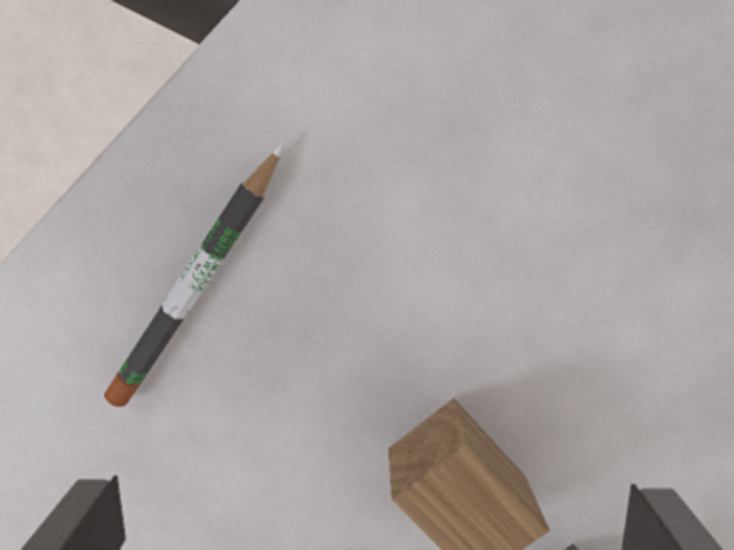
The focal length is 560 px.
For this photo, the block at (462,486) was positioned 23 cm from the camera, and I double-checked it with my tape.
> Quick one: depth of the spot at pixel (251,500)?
Around 27.8 cm.
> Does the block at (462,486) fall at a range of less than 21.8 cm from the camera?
No.
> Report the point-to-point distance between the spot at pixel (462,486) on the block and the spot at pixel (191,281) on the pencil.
Around 14.1 cm.
